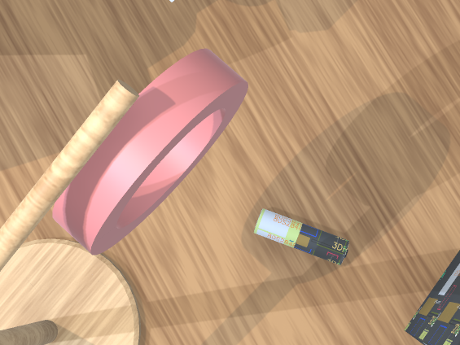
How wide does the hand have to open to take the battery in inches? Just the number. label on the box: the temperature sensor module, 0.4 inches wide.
0.7
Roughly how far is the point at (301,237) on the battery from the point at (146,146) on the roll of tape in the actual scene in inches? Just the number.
10.6
